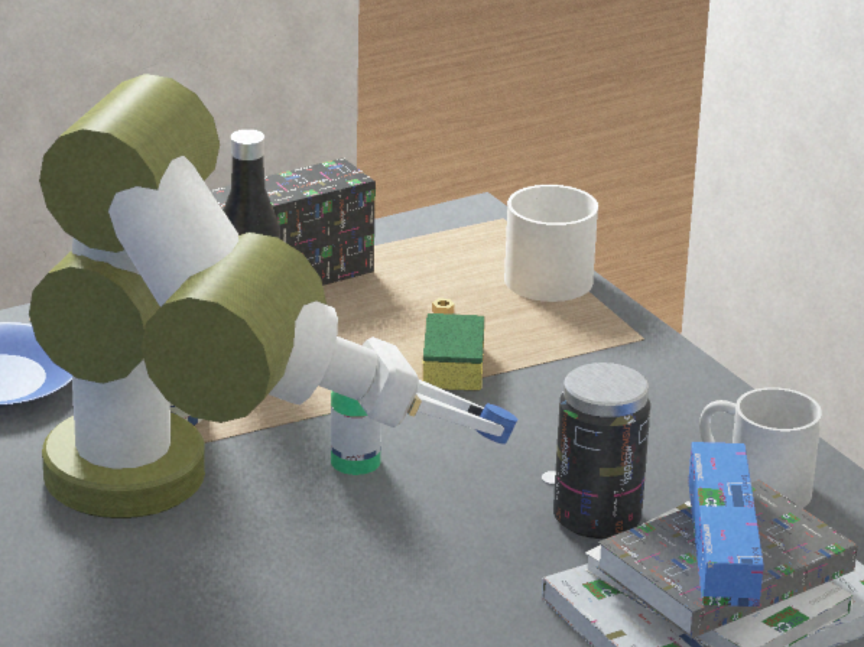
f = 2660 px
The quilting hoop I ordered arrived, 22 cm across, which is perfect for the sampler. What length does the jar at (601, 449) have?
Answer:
~15 cm
